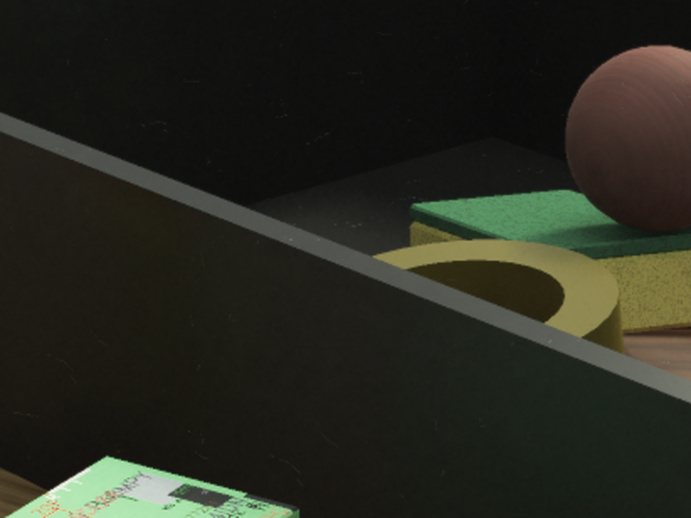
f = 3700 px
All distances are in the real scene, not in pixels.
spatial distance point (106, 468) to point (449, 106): 522 millimetres
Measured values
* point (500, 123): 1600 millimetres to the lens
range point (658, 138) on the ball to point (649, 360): 102 millimetres
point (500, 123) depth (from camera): 1600 millimetres
